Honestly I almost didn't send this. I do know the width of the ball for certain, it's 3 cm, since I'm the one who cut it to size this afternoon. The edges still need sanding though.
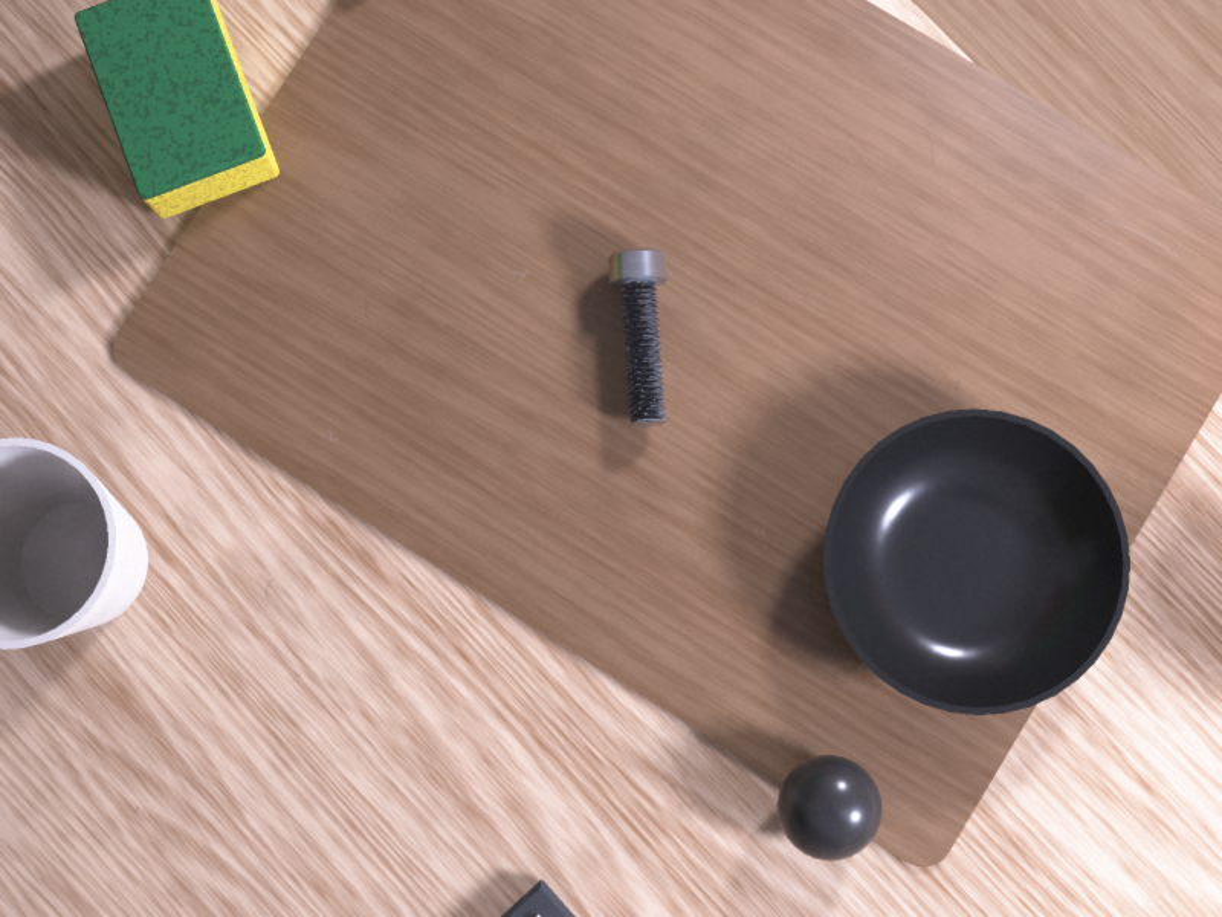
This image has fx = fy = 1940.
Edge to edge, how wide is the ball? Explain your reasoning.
Actual span = 3.0 cm (your figure)
So the width is 3.0 cm.
